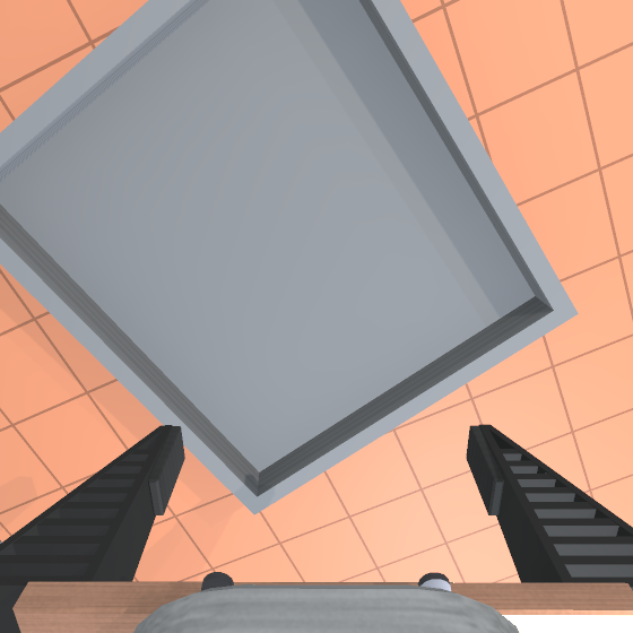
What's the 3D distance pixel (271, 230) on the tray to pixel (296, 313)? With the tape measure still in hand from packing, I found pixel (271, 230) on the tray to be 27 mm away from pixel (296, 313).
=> Straight line: 27 mm.
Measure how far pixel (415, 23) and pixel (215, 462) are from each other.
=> Straight line: 138 mm.
